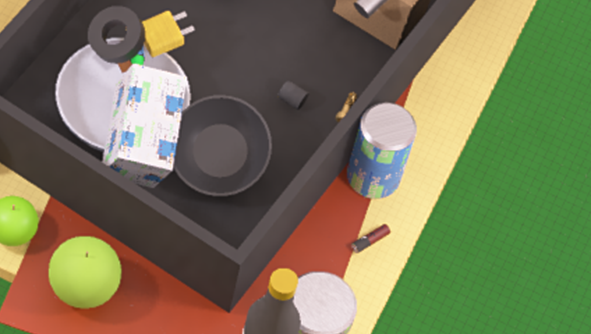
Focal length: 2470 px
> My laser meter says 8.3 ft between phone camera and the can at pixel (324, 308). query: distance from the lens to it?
8.3 ft
